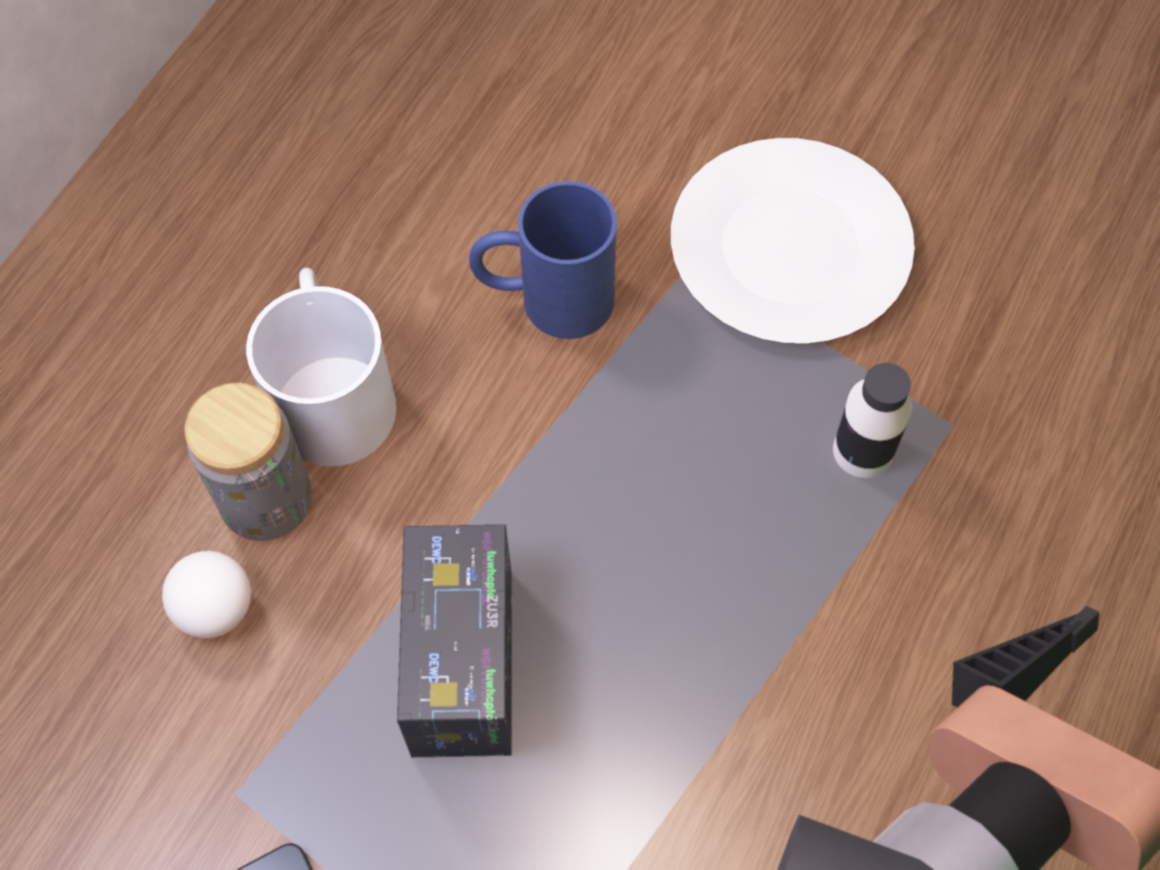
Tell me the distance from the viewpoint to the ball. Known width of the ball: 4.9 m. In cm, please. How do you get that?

4.9 m can't be right, so I'll go by the picture.
True size ≈ 5.5 cm
Edges: (167, 614), (246, 575)
Apparent size = √((246 − 167)² + (614 − 575)²) = 88 px
Focal length ≈ 1580 px
Depth = focal length × true size ÷ apparent size = 1580 × 5.5 ÷ 88 = 98.8 cm
